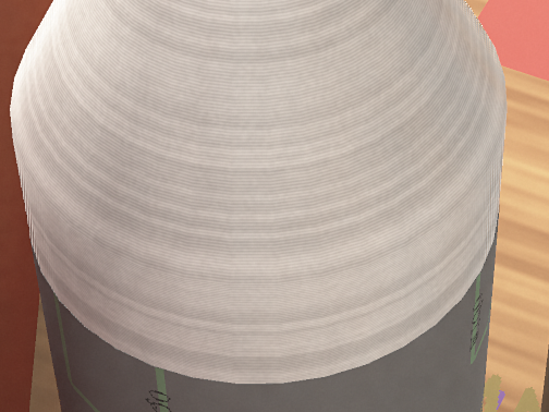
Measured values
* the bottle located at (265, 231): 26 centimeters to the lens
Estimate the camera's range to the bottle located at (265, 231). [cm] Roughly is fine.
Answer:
26 centimeters.
